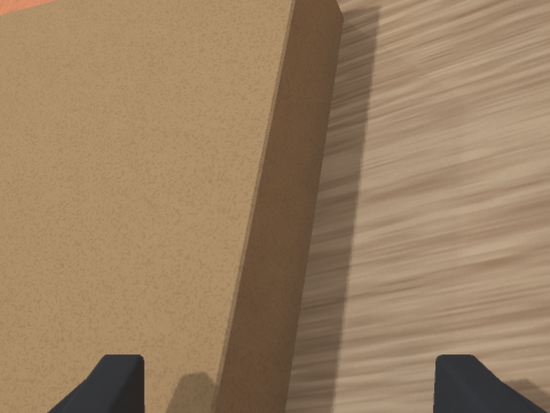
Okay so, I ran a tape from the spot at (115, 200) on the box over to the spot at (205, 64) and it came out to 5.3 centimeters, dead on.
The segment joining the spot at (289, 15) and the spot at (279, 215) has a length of 6.4 centimeters.
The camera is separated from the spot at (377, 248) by 16.4 centimeters.
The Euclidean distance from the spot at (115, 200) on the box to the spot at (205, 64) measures 5.3 centimeters.
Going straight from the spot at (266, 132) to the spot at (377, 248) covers 5.2 centimeters.
